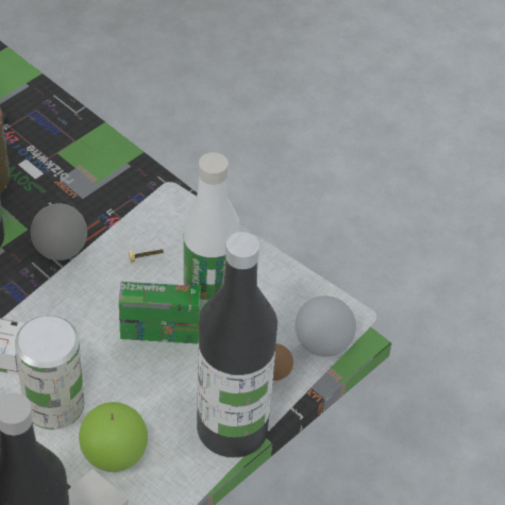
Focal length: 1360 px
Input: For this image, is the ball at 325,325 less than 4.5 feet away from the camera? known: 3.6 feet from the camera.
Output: Yes
